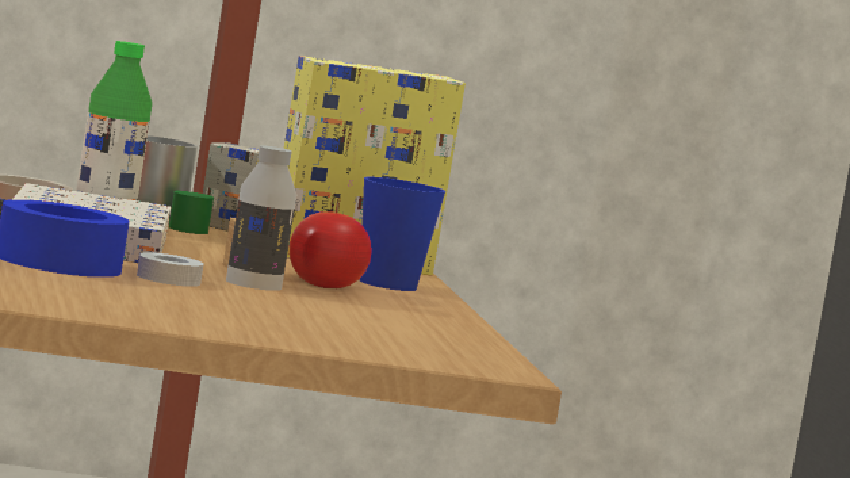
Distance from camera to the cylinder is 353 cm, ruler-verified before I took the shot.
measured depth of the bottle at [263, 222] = 313 cm
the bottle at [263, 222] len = 16 cm
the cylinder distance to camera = 353 cm
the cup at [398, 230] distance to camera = 329 cm
